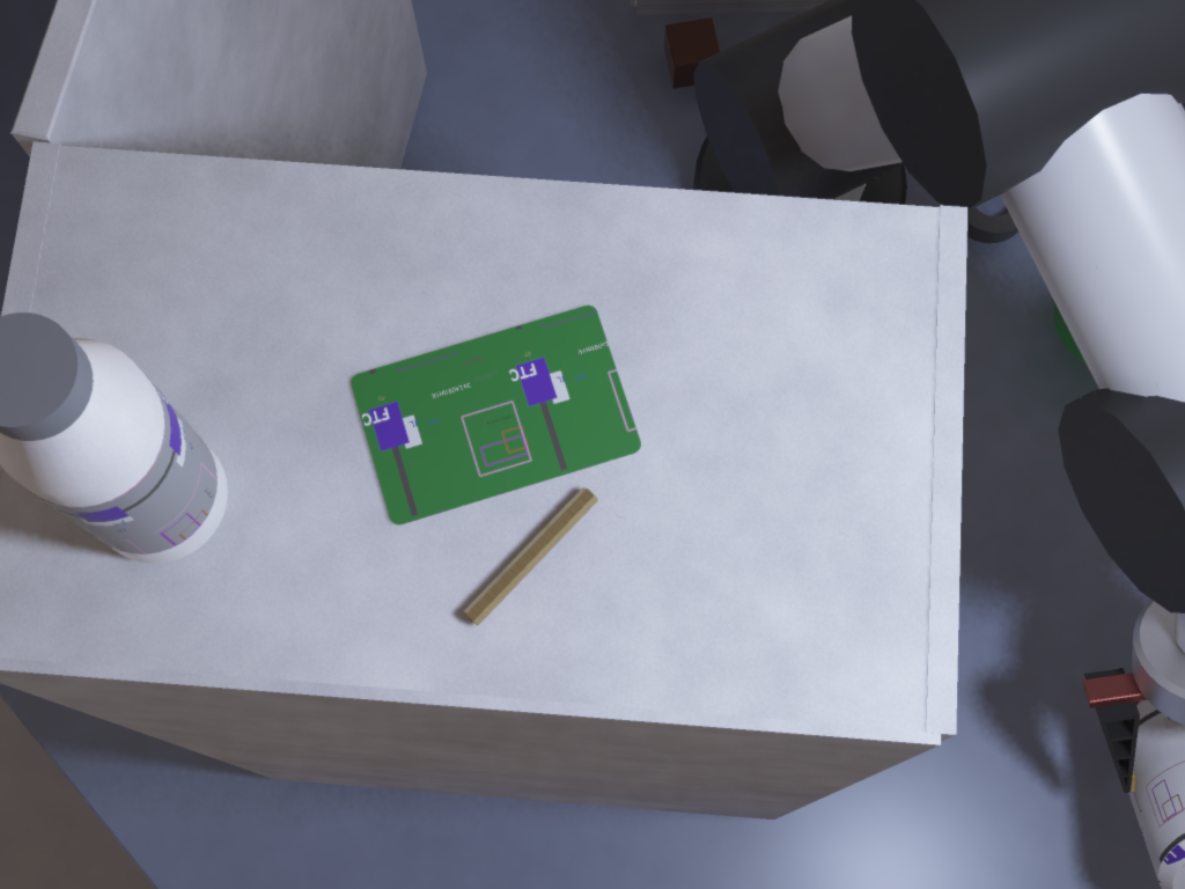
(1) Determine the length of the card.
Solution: About 3 inches.
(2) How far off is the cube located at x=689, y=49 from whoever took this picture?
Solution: About 45 inches.
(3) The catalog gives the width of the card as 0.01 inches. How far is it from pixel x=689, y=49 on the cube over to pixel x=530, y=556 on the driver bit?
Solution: About 27 inches.
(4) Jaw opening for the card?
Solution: That 0.01 inches doesn't fit this picture. I'd estimate 2 inches.
